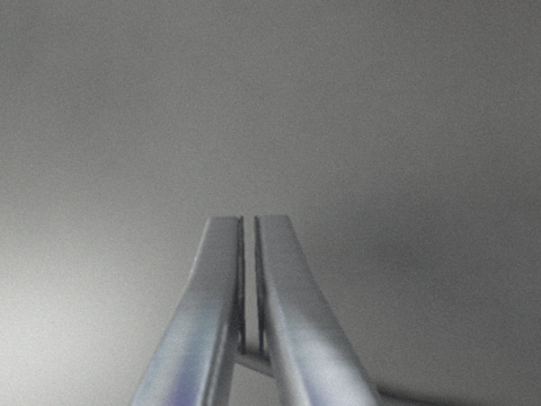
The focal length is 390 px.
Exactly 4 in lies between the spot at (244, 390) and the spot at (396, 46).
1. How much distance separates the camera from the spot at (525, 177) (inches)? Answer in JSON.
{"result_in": 4}
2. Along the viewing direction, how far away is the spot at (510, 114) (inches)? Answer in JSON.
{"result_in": 4}
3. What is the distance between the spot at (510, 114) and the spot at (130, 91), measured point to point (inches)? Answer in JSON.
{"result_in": 4}
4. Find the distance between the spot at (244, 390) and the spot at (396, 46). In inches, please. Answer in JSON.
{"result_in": 4}
